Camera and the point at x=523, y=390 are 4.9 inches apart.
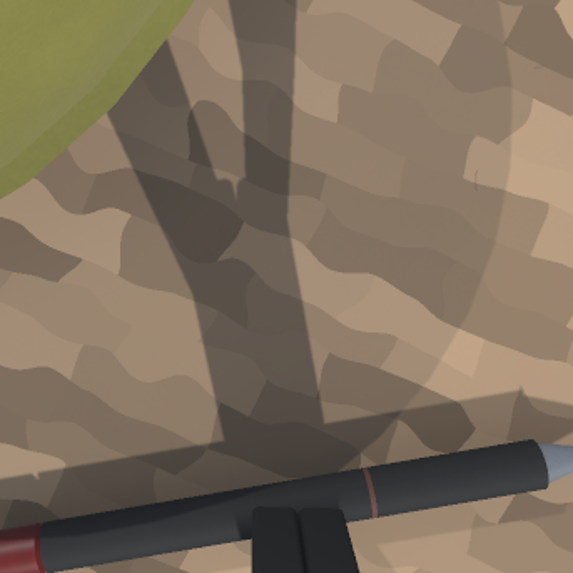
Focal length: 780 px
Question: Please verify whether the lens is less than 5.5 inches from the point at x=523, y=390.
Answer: Yep

